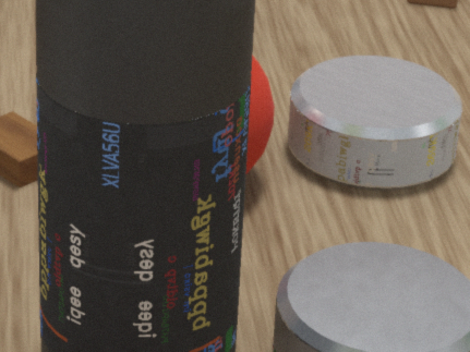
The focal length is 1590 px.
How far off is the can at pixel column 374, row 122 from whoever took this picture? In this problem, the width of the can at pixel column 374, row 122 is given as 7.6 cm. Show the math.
Real span = 7.6 cm (as stated)
Opposite edges: (289, 113), (458, 132)
Apparent span = sqrt((458 - 289)^2 + (132 - 113)^2) = 170 px
Distance = focal length * real span / apparent span = 1590 * 7.6 / 170 = 71.1 cm
